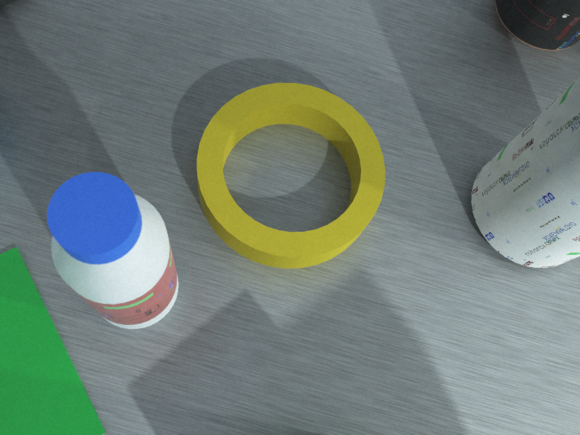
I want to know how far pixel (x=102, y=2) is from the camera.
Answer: approximately 364 mm
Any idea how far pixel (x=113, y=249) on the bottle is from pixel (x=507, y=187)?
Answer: approximately 204 mm
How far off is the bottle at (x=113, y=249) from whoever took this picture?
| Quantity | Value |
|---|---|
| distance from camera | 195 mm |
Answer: 195 mm
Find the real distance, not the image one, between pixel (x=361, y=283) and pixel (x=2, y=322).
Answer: approximately 188 mm
